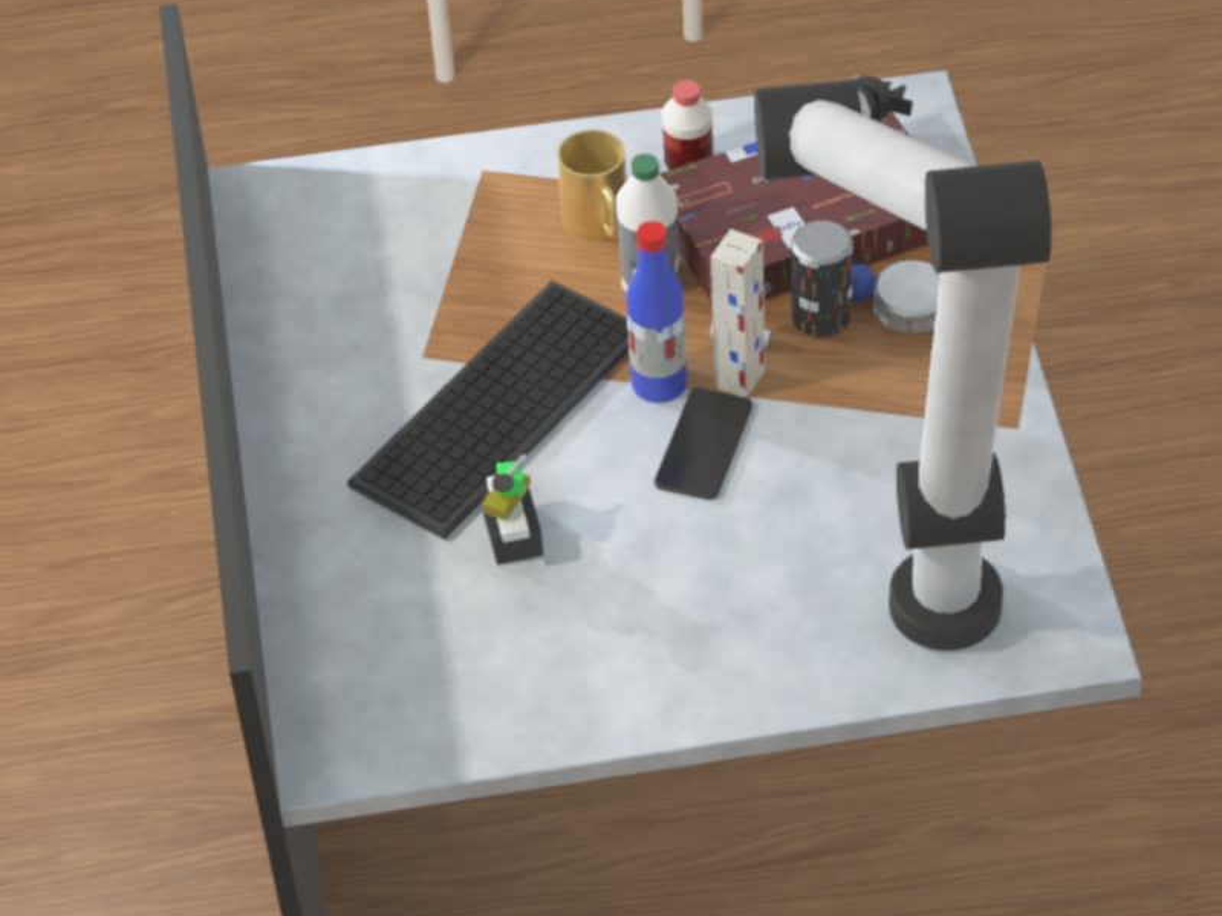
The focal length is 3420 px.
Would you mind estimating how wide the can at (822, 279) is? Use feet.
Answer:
0.2 feet.
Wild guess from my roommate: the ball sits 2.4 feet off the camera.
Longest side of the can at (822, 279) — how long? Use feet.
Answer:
0.4 feet.
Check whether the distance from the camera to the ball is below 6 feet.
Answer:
No.
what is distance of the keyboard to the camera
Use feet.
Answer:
12 feet.
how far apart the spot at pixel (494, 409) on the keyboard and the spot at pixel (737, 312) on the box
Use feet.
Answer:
0.9 feet.
